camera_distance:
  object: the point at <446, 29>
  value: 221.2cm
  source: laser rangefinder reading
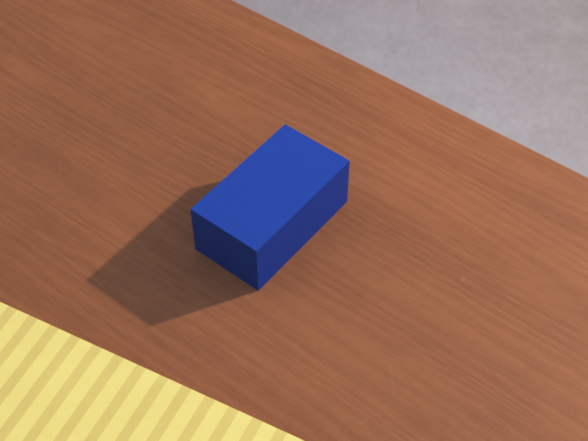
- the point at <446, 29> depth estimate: 221.2cm.
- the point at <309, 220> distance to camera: 56.2cm.
